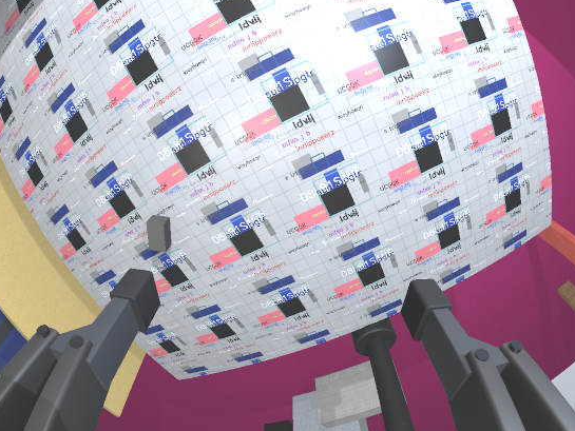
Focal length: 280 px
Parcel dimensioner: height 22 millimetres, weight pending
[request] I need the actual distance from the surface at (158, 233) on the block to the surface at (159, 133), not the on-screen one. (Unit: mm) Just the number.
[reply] 149
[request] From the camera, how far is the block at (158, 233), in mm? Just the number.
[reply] 396
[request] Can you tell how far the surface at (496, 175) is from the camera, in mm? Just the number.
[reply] 383
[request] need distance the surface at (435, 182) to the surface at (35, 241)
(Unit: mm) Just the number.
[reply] 973
